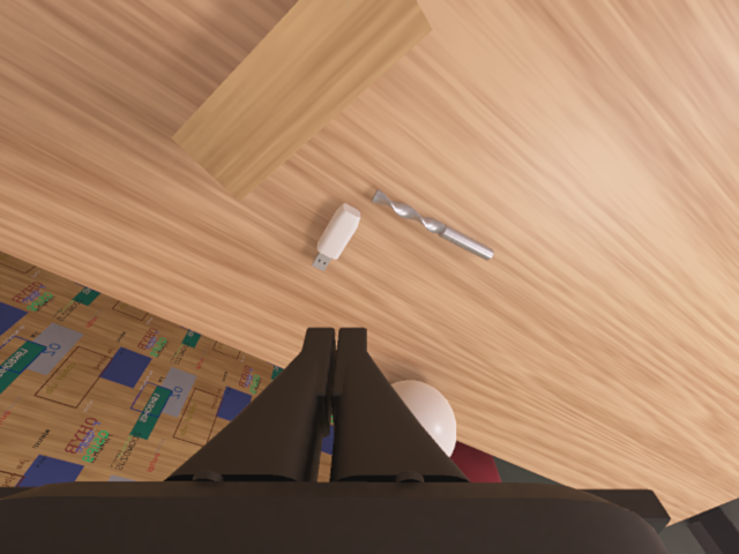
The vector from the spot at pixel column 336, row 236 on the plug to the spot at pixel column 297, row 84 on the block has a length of 7.9 centimeters.
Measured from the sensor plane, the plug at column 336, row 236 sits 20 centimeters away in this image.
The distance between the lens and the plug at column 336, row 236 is 20 centimeters.
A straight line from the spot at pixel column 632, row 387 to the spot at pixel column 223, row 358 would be 63.7 centimeters long.
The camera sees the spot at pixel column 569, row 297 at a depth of 24.9 centimeters.
